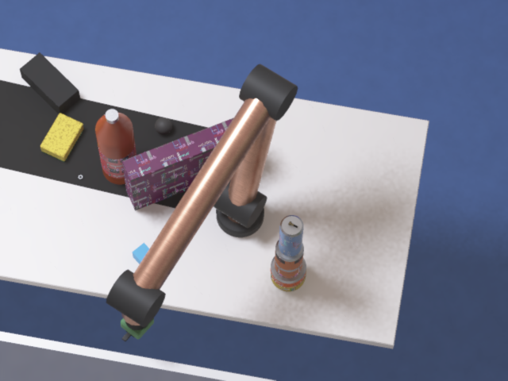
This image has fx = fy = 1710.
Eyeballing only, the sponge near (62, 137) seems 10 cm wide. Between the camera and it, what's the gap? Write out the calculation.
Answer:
Real span ≈ 7.4 cm
Endpoints: (49, 130), (74, 144)
Span in the image = √((74 - 49)² + (144 - 130)²) = 29 px
Depth = focal length · real span / span in the image = 1710 · 7.4 / 29 = 436.3 cm
